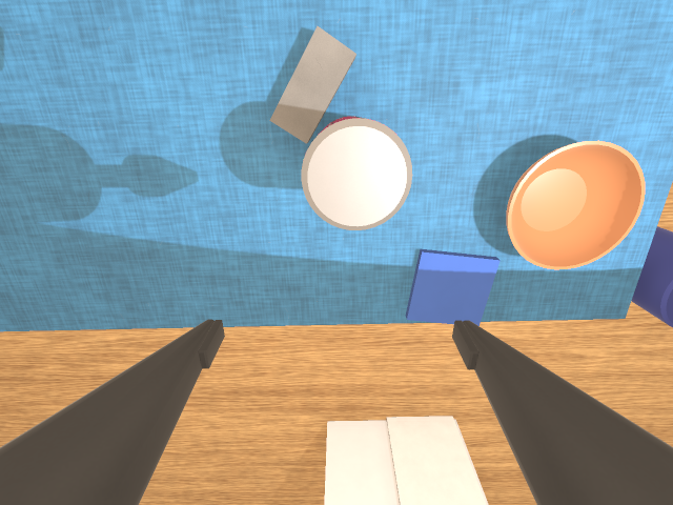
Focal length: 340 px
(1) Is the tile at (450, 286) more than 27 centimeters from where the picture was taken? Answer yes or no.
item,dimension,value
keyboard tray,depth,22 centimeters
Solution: yes
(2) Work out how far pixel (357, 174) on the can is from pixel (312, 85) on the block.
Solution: Somewhere around 11.8 centimeters.
